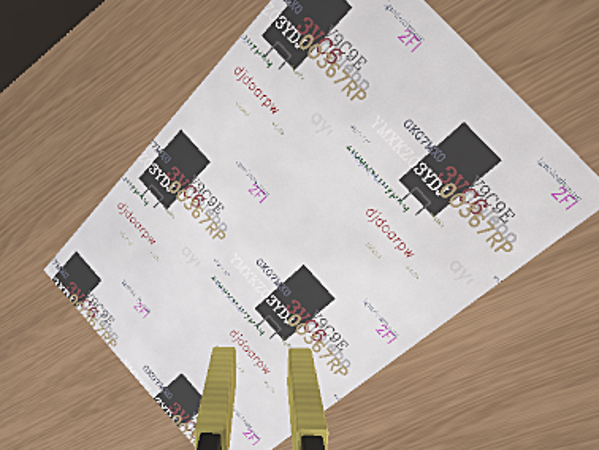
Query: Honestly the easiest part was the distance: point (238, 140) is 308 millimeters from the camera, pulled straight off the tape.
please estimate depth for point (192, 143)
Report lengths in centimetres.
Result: The depth is 31.3 centimetres.
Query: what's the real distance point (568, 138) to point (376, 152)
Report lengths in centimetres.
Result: I get 11.6 centimetres.
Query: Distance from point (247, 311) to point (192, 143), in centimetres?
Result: I get 14.2 centimetres.
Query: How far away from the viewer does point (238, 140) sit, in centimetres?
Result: It's 30.8 centimetres away.
